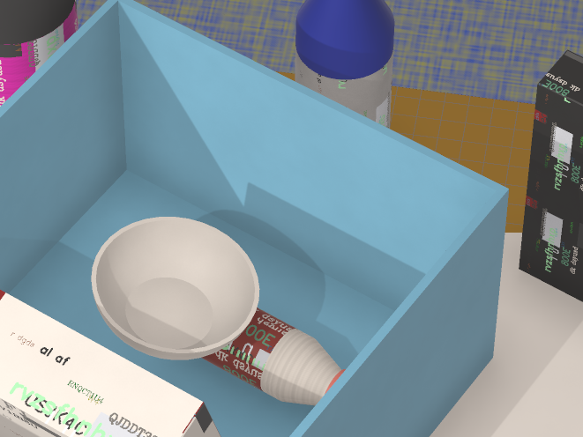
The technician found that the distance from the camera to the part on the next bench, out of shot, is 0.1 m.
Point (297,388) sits 2 m from the camera.
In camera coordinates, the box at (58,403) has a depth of 1.8 m.
